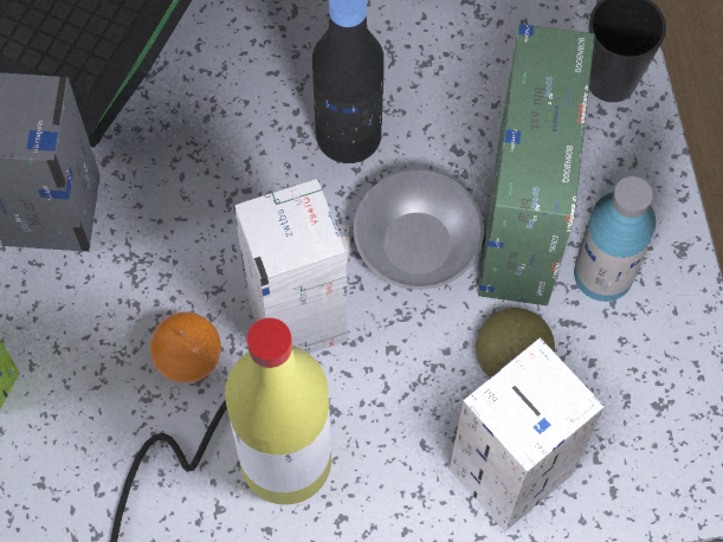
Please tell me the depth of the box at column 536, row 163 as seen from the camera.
1282 mm
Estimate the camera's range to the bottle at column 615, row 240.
1332 mm
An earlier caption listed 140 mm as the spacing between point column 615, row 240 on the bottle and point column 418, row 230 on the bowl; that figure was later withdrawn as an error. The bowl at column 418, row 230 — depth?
1465 mm
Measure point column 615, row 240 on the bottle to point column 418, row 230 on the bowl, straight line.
204 mm
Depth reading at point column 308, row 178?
1488 mm
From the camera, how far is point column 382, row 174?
1490 mm
